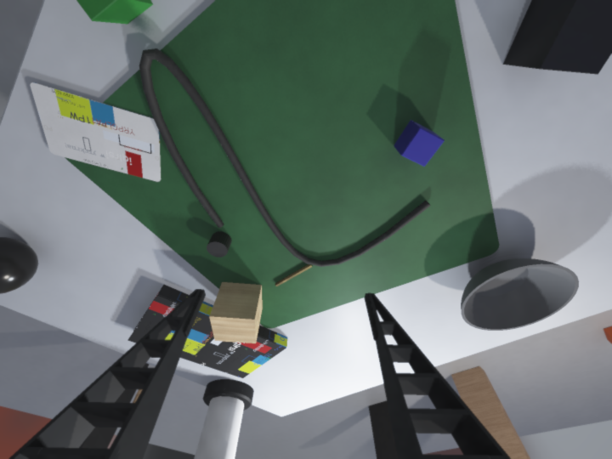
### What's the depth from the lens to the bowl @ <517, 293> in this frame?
Approximately 29.3 cm.

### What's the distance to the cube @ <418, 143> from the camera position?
17.8 cm, roughly.

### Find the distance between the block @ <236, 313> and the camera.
Depth: 26.9 cm.

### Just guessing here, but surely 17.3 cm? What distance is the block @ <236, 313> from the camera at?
The camera is 26.9 cm from the block @ <236, 313>.

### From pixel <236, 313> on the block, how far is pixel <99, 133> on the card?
I get 19.9 cm.

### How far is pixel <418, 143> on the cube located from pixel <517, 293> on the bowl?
About 24.1 cm, straight-line.

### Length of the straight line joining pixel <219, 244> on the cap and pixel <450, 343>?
About 35.9 cm, straight-line.

